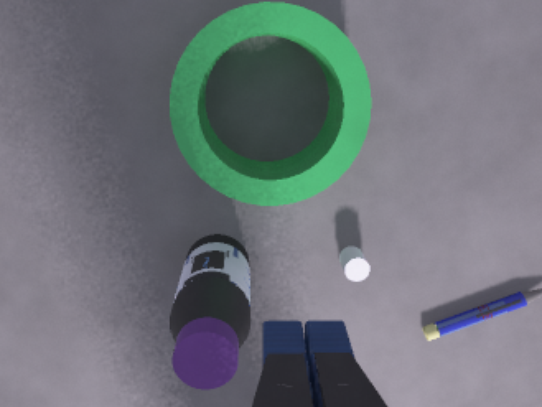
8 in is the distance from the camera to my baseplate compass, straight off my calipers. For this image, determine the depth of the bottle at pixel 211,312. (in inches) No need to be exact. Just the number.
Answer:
10
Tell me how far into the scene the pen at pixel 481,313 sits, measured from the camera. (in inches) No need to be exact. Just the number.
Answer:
14
